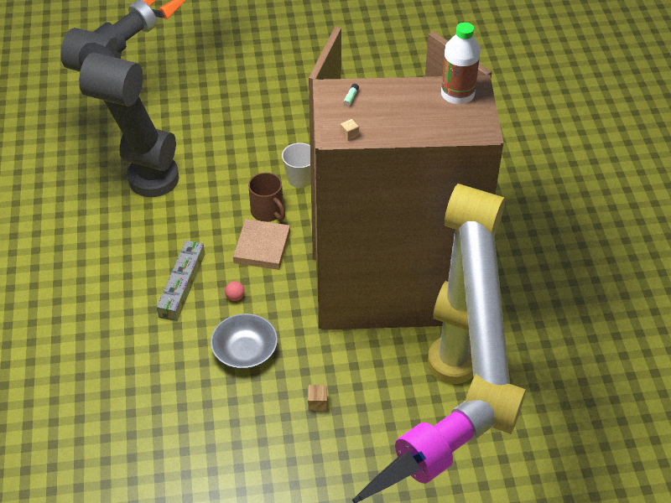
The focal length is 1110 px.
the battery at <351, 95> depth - 2 m
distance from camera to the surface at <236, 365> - 2.3 m
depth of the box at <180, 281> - 2.4 m
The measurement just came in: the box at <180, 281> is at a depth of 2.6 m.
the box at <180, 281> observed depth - 2.6 m
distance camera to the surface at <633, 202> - 2.8 m
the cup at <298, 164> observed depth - 2.9 m
